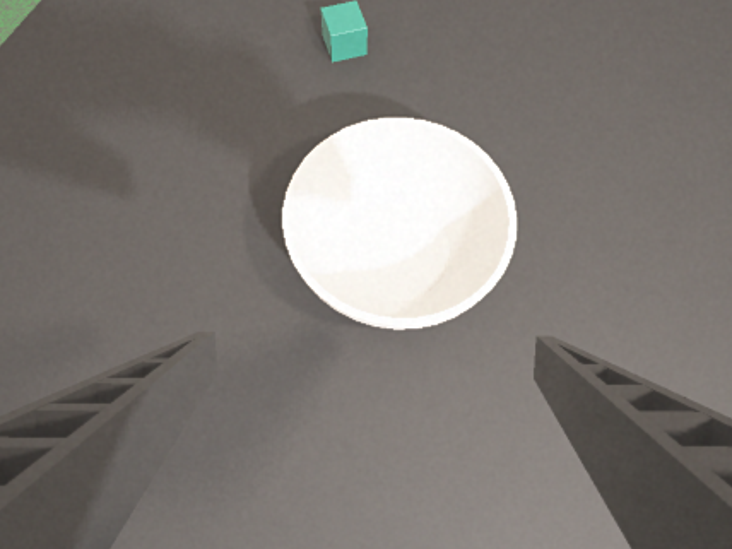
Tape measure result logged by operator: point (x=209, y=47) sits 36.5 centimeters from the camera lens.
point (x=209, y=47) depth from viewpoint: 36.5 centimeters
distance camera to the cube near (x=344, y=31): 34.4 centimeters
